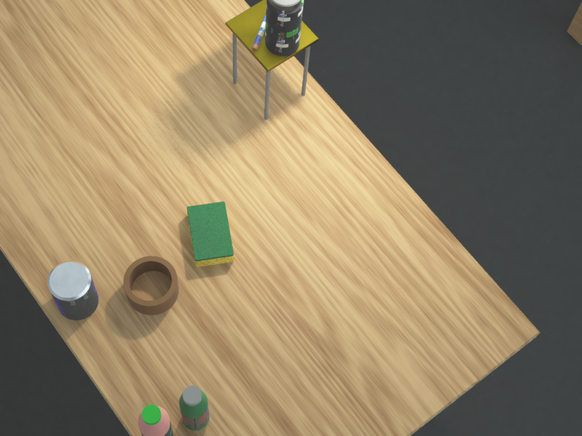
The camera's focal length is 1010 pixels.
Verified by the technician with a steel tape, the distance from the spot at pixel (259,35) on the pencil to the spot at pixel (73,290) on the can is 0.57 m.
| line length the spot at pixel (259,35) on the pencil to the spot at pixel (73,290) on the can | 0.57 m |
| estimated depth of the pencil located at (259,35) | 1.85 m |
